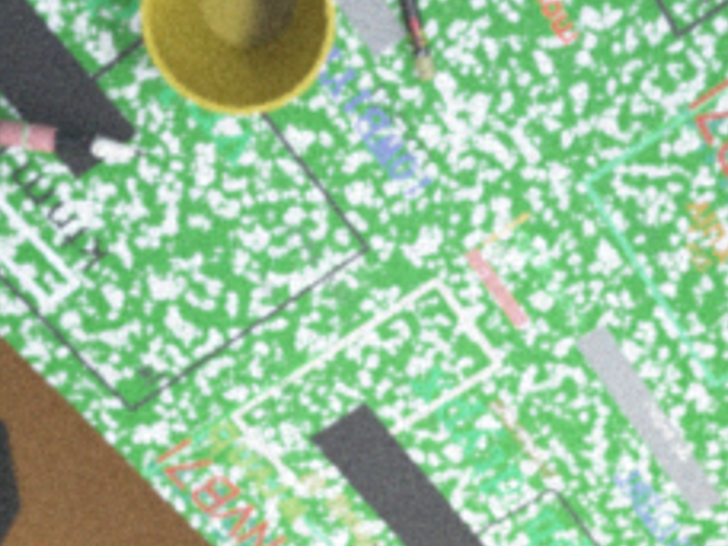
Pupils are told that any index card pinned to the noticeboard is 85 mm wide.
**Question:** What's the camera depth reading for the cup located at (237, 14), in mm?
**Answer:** 412 mm

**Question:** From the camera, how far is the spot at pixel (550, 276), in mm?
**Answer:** 498 mm

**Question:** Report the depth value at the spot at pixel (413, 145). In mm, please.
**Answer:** 455 mm

